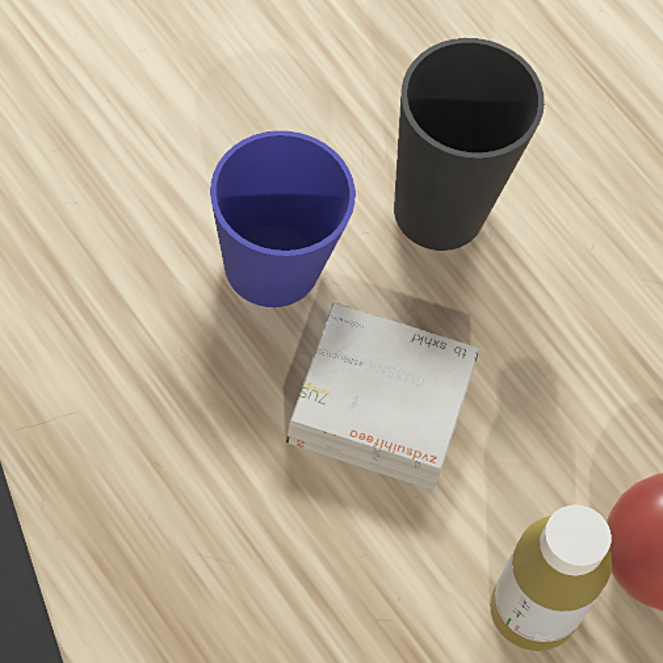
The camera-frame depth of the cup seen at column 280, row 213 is 106.7 centimeters.
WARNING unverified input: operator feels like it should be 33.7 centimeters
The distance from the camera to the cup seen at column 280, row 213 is 106.7 centimeters.
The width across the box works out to 8 centimeters.
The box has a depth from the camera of 100.8 centimeters.
